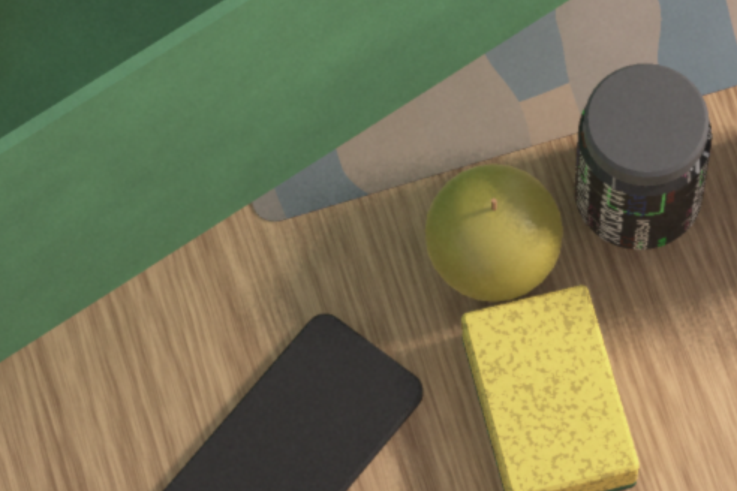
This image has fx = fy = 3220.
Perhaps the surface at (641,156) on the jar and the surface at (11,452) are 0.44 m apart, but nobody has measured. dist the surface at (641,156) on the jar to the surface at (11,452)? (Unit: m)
roughly 0.36 m
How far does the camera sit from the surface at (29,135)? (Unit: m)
roughly 1.48 m
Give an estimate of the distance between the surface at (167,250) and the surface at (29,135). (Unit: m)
roughly 0.22 m
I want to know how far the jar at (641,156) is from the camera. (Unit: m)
roughly 1.6 m
